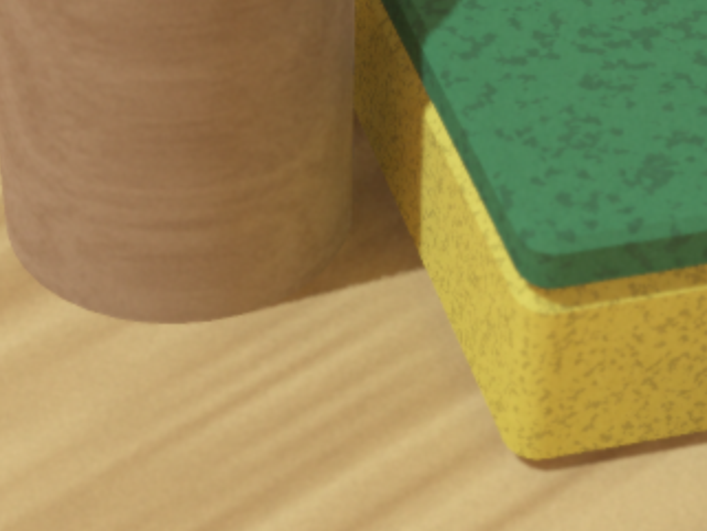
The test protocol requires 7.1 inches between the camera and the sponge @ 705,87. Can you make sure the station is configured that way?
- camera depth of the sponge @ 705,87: 8.3 inches.
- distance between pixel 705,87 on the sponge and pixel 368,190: 1.8 inches.
